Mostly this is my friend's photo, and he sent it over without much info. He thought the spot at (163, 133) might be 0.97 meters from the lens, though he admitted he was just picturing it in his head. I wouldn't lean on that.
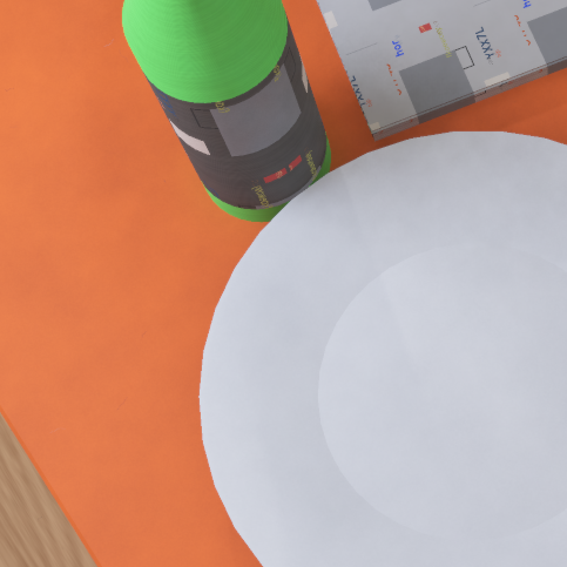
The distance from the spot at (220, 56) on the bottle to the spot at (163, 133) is 0.165 meters.
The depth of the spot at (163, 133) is 0.765 meters.
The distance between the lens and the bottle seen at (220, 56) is 0.604 meters.
